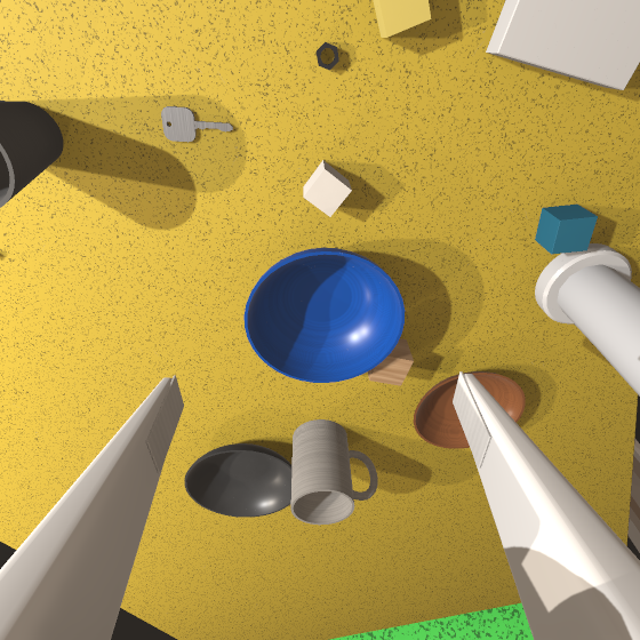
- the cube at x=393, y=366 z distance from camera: 45 cm.
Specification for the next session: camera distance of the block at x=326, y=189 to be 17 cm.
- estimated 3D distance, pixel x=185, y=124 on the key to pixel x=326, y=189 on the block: 12.8 cm.
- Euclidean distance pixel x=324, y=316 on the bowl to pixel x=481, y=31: 28.5 cm.
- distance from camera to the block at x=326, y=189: 34.3 cm.
